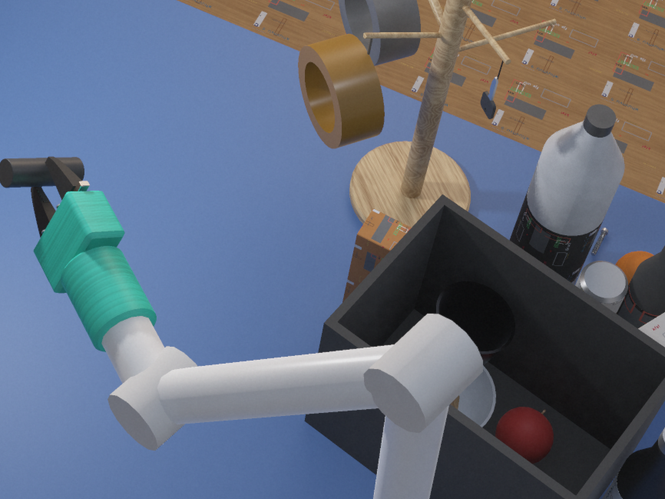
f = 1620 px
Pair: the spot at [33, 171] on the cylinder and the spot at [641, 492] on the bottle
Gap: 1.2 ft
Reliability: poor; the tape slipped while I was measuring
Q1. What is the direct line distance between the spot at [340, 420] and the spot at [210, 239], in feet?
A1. Somewhere around 1 ft.

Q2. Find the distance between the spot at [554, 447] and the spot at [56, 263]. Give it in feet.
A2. The distance is about 2.1 ft.

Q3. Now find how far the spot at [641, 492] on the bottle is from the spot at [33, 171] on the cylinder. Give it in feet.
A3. Roughly 2.2 ft.

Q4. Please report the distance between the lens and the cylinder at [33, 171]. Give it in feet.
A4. The camera is 4.8 ft from the cylinder at [33, 171].

